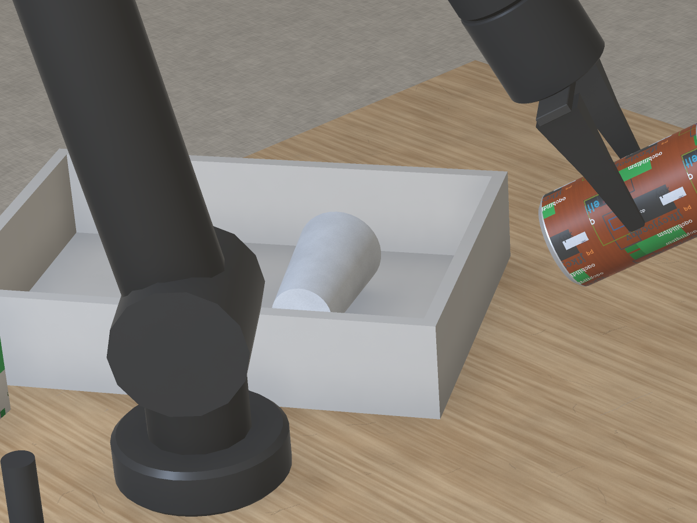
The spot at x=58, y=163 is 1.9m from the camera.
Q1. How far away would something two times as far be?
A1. That would be 3.8m.

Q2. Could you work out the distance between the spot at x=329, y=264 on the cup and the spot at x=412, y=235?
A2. It comes to 0.15m.

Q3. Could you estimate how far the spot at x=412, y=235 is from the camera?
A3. It's 1.87m away.

